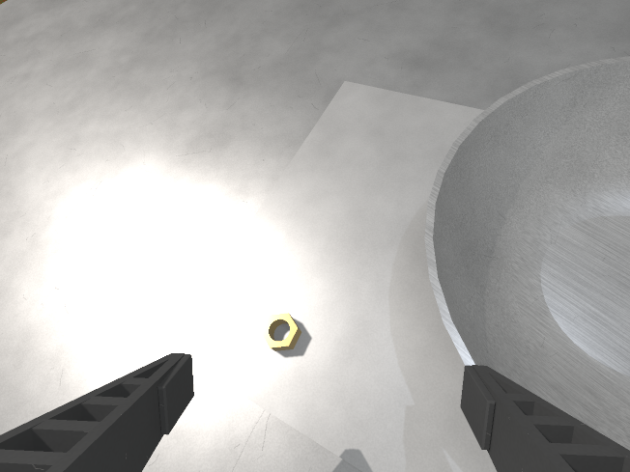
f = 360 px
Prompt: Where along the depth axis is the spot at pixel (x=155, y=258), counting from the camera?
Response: 22.2 cm

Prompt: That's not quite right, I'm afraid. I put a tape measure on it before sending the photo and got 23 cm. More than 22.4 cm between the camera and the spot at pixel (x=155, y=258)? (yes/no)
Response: yes

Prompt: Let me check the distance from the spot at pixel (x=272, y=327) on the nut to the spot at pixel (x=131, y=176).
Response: 16.9 cm

